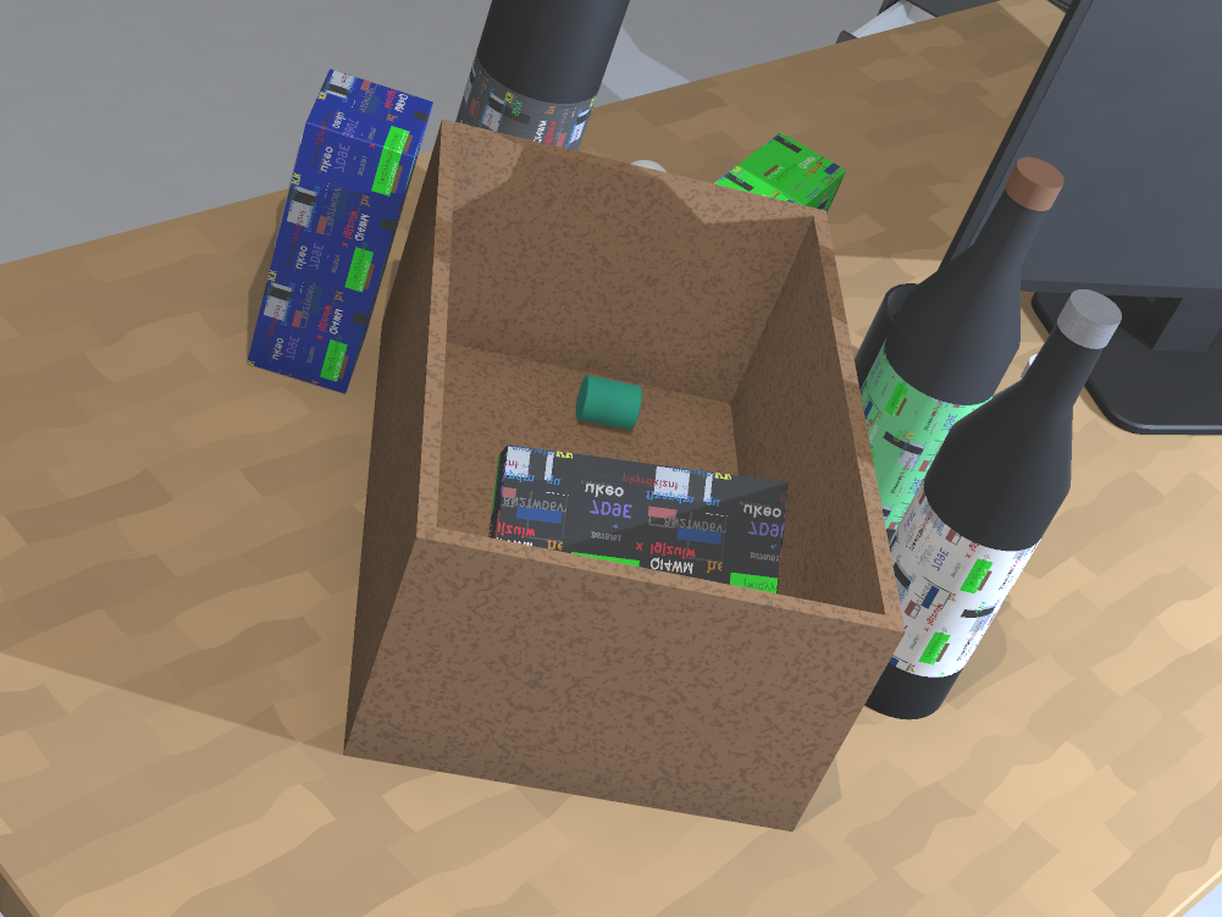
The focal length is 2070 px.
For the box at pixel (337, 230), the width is 0.2 ft.
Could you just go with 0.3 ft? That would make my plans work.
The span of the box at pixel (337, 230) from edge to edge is 0.2 ft.
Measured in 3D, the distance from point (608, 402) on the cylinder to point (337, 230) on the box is 0.7 ft.
